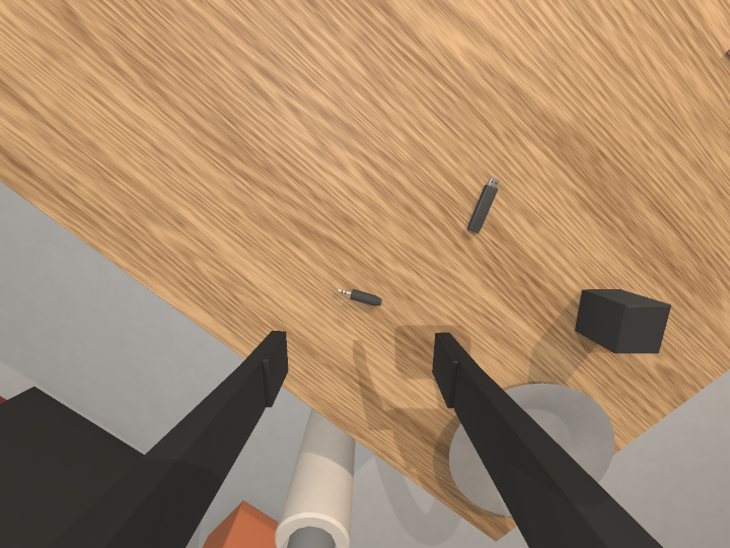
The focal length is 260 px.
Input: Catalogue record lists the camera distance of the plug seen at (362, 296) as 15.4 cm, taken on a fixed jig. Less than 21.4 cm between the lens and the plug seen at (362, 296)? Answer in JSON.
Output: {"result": true}
